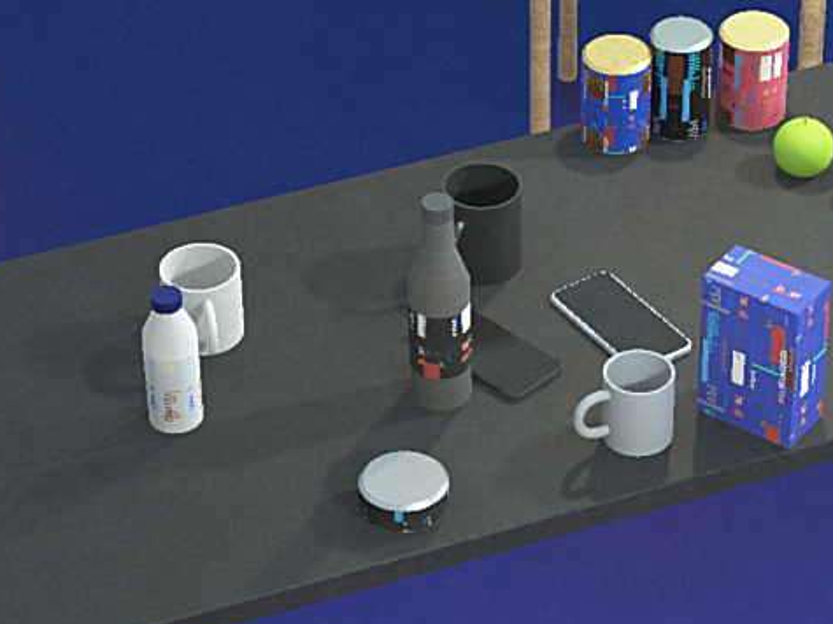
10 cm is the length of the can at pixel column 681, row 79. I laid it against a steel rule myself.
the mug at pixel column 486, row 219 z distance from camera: 263 cm.
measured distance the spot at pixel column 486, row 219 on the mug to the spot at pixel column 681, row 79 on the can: 24 cm.
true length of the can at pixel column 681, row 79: 10 cm.
